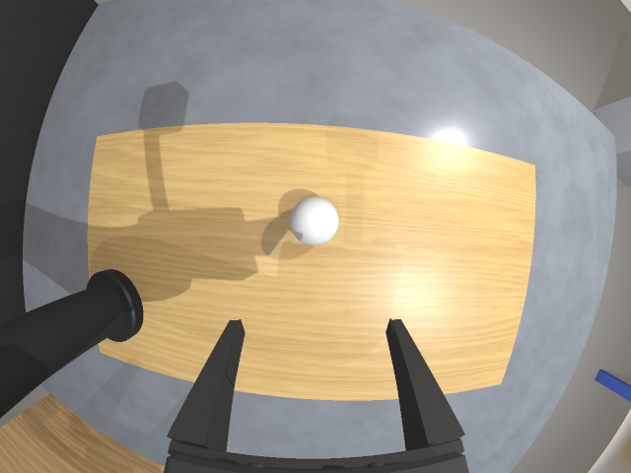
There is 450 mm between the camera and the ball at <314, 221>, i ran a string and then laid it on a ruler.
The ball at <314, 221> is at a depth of 450 mm.
